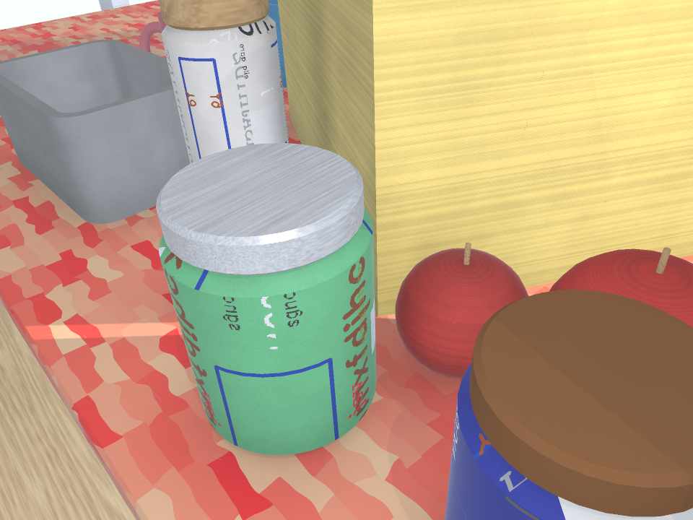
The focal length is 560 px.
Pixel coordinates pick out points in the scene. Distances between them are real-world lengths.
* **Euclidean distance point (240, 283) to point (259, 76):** 17.3 centimeters
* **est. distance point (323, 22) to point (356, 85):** 7.2 centimeters
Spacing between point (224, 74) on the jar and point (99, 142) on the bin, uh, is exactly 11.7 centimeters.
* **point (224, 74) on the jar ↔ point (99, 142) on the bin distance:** 11.7 centimeters
